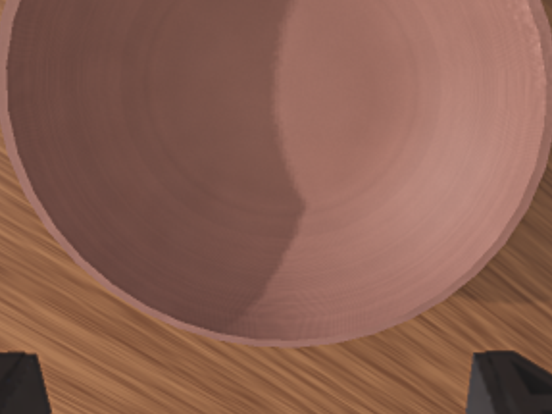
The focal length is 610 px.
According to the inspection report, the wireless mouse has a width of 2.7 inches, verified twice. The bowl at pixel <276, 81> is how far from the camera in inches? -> approx. 7.6 inches
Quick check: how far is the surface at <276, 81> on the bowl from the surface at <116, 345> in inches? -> approx. 5.4 inches
